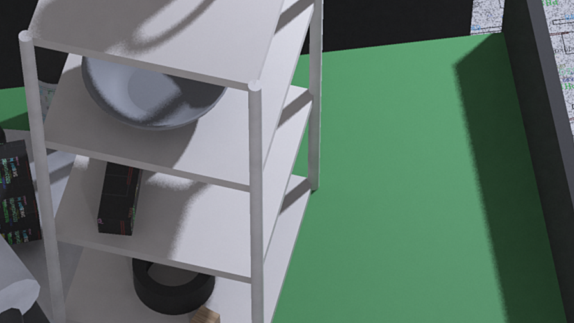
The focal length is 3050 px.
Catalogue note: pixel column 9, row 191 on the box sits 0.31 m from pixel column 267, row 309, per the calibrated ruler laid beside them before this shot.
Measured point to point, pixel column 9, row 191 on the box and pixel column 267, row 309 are 0.31 m apart.
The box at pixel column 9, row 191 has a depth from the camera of 3.32 m.
